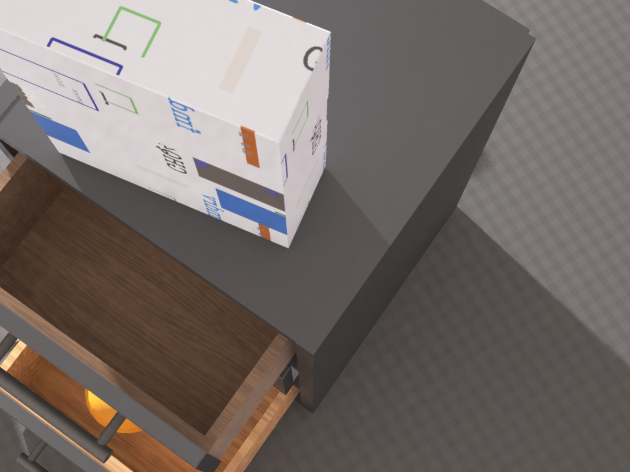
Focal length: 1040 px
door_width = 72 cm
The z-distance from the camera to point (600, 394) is 106.4 cm.
